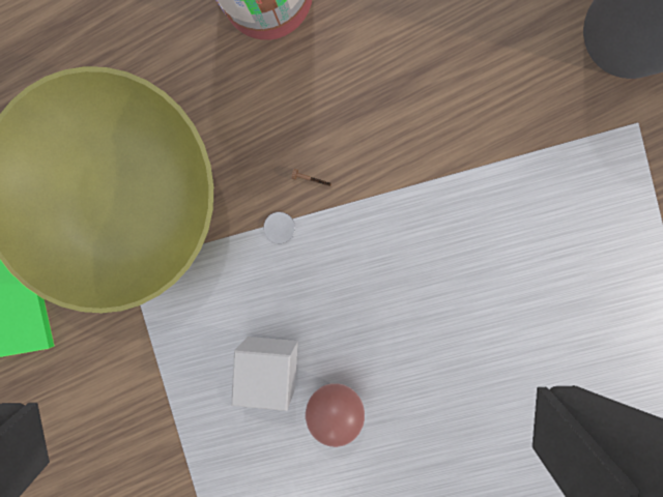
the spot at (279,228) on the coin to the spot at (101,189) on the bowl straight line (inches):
5.1
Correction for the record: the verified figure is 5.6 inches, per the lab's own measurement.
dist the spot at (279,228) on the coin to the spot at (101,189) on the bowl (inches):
5.6
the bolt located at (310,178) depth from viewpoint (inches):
13.2
